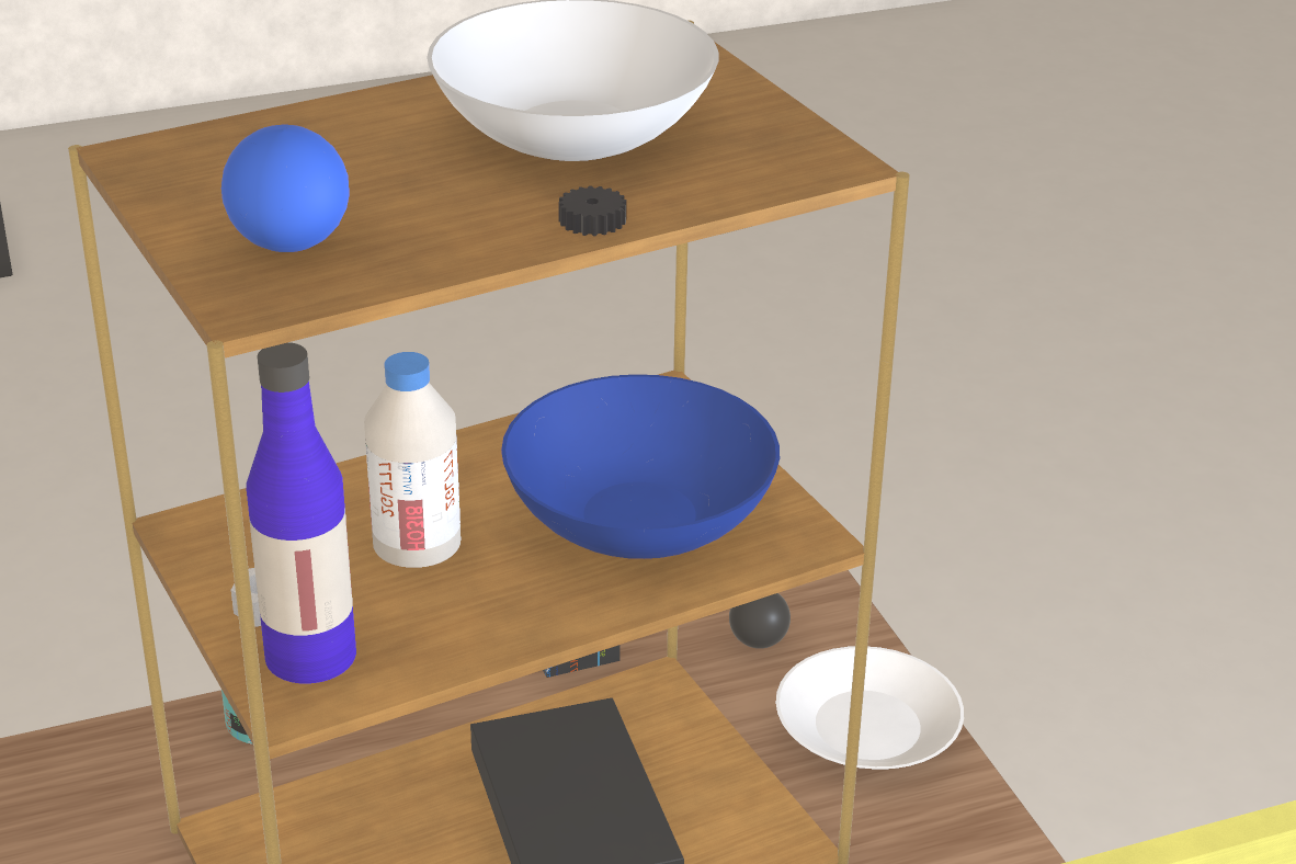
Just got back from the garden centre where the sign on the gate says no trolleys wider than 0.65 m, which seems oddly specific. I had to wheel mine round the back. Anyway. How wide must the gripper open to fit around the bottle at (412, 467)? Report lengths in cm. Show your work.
Distance from the camera: about 145.5 cm
Opposite edges: (367, 462), (456, 457)
Apparent size = sqrt((456 - 367)^2 + (462 - 457)^2) = 89 px
Focal length: about 2140 px
Physical size = distance from the camera * apparent size / focal length = 145.5 * 89 / 2140 = 6.1 cm
